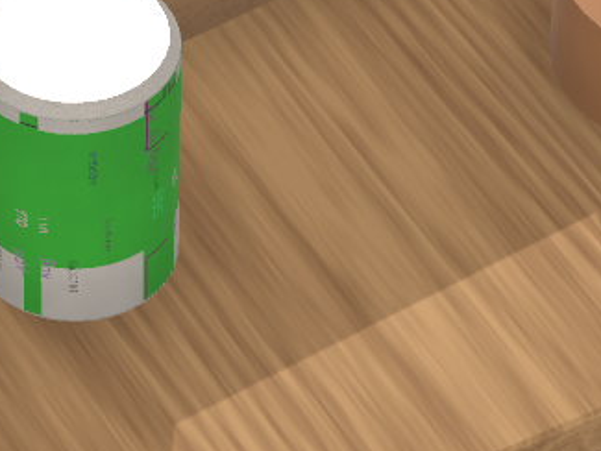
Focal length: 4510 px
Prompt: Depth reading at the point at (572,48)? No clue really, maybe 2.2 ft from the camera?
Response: 5.5 ft.

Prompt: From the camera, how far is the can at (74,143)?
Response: 5 ft.

